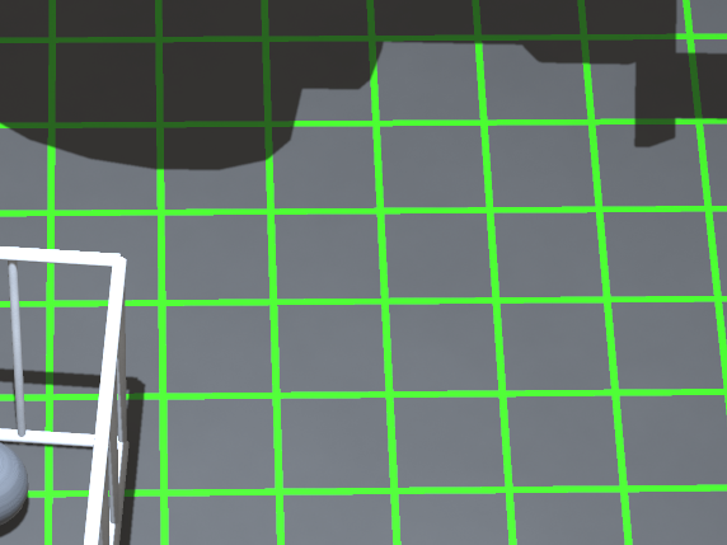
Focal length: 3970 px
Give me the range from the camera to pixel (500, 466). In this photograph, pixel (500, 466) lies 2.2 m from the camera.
That's 2.2 m.
